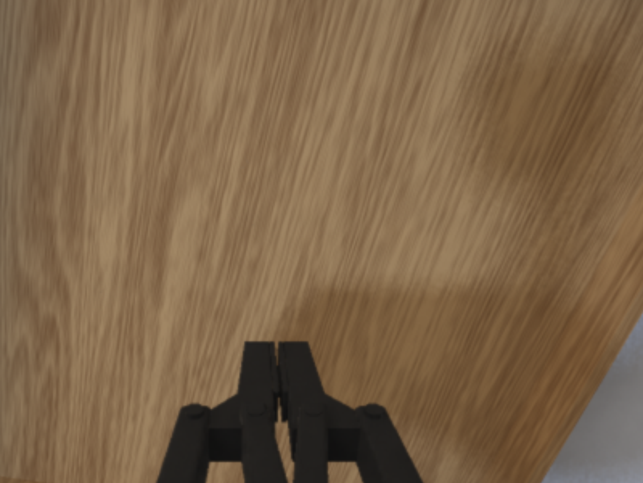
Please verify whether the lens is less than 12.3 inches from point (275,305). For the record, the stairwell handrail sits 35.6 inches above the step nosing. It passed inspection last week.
Yes.
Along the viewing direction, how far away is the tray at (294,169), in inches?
9
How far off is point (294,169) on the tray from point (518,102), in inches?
3.5
